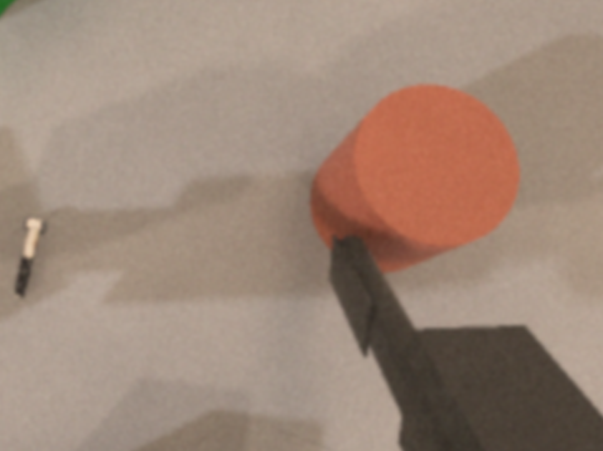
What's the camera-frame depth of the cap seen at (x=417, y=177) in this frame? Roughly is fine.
That's 14 cm.
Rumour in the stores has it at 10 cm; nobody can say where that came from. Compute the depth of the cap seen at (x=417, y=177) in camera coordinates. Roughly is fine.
Roughly 14 cm.
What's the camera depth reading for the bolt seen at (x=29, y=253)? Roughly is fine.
It's about 14 cm away.
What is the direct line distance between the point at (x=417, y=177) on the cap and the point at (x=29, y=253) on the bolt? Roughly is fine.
I'd say 8 cm.
